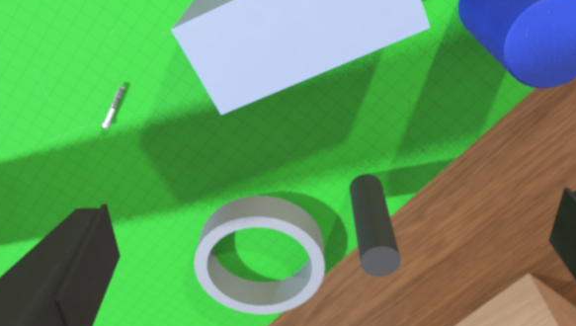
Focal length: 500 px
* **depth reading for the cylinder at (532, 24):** 0.214 metres.
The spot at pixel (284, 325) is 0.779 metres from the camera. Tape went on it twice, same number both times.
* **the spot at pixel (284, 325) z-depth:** 0.779 metres.
